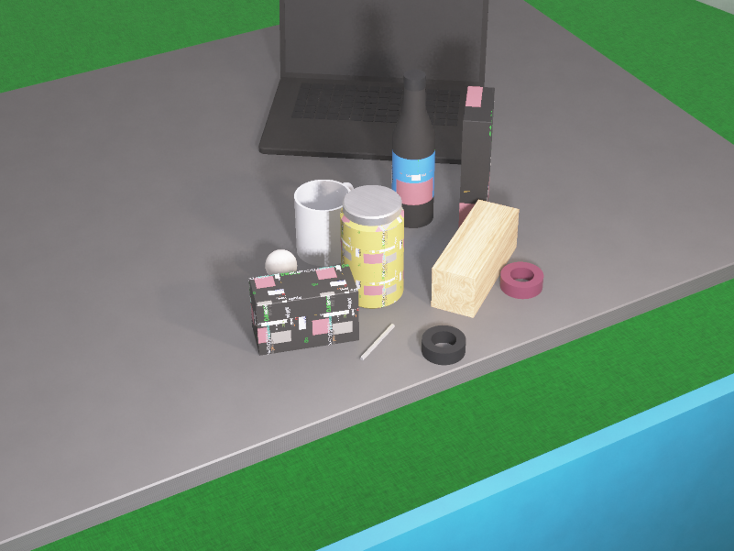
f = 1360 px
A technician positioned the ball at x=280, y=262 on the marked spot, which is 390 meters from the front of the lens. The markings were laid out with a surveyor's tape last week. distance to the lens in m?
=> It looks closer to 1.82 meters, so I'd double-check that 390 meters.
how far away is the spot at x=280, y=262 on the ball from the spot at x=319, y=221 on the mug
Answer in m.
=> 0.08 meters.
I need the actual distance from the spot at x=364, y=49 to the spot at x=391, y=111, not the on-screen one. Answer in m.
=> 0.13 meters.
